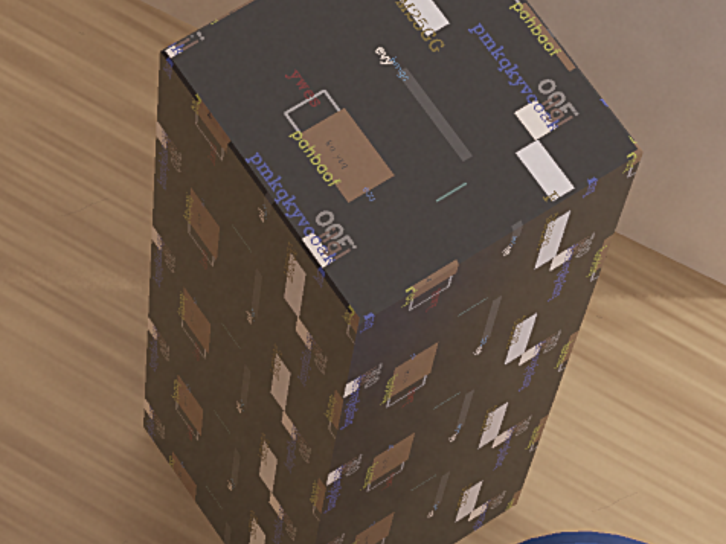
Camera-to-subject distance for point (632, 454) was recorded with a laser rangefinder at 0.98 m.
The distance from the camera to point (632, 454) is 0.98 m.
